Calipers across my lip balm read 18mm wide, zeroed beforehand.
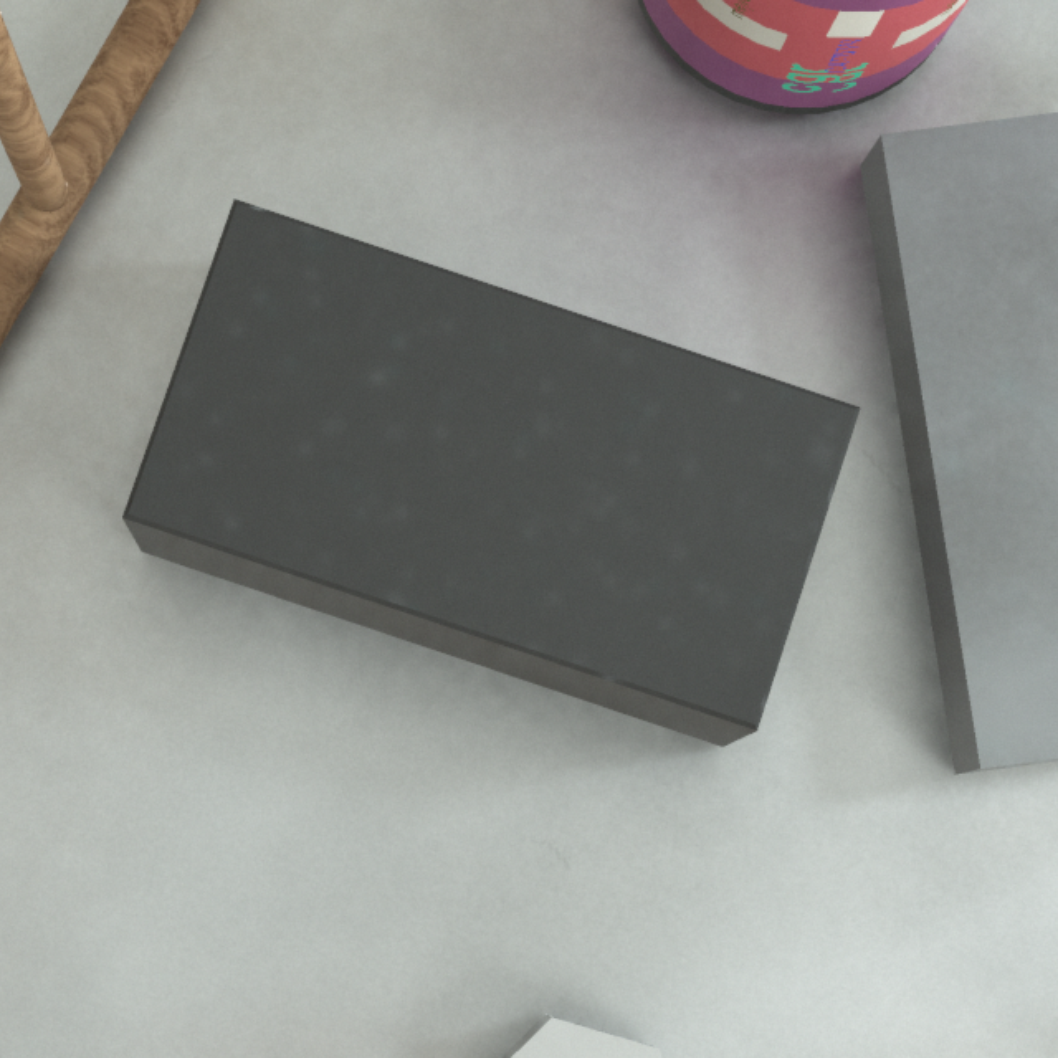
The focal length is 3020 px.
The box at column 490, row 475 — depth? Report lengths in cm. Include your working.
Actual size ≈ 6.3 cm
Opposite edges: (431, 649), (546, 303)
Size in pixels = √((546 − 431)² + (649 − 303)²) = 365 px
Depth = focal length × actual size ÷ size in pixels = 3020 × 6.3 ÷ 365 = 52.1 cm
